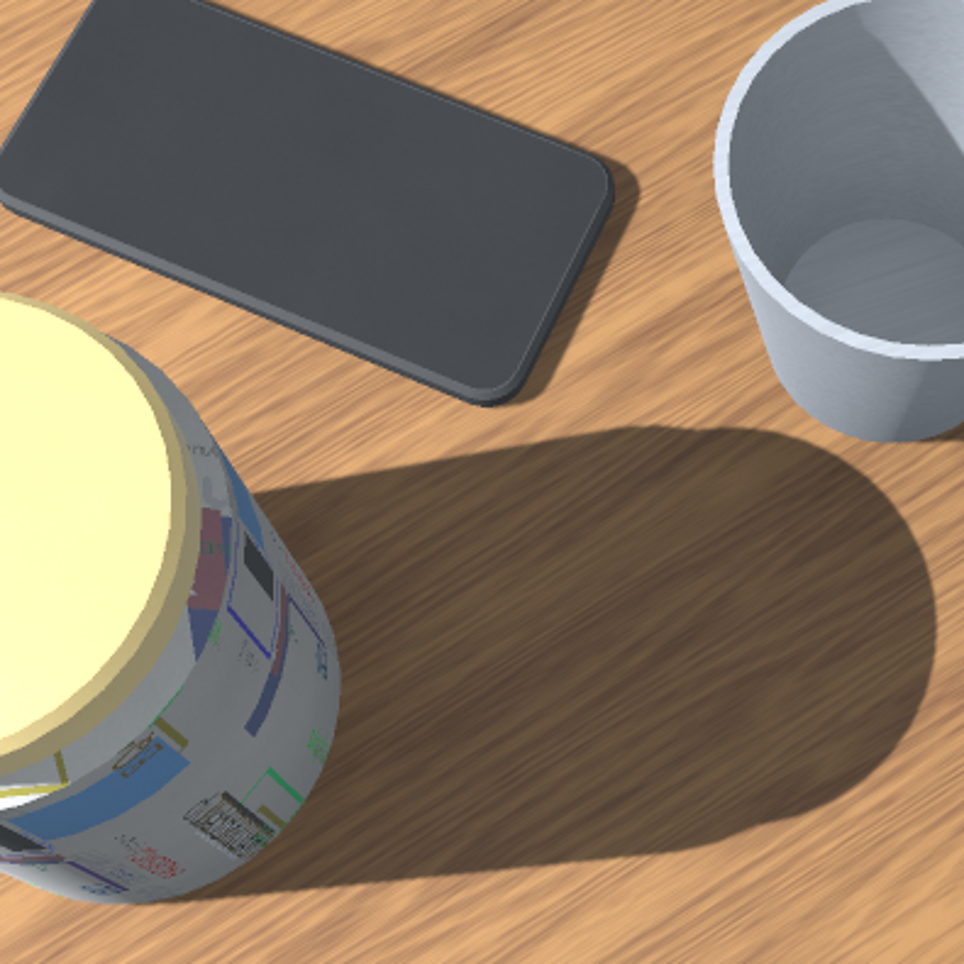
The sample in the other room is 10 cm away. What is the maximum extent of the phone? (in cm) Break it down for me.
Distance: about 50.8 cm
Edge pixels: (44, 76), (568, 295)
Apparent size = sqrt((568 - 44)^2 + (295 - 76)^2) = 568 px
Focal length: about 2090 px
Real size = distance * apparent size / focal length = 50.8 * 568 / 2090 = 13.8 cm
